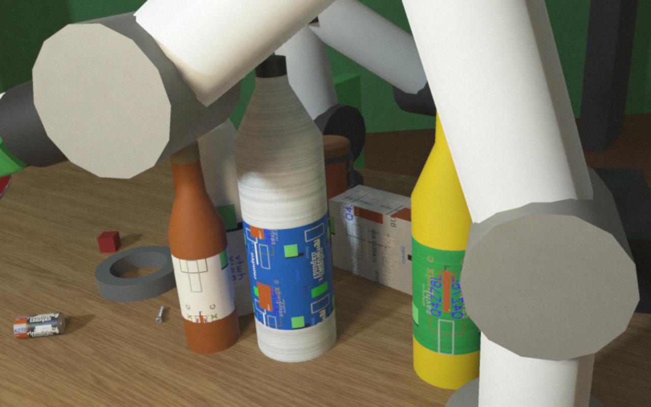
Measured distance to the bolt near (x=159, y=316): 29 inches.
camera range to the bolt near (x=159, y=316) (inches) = 29
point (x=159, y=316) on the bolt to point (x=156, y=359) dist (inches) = 3
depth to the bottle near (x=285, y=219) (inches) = 23.2
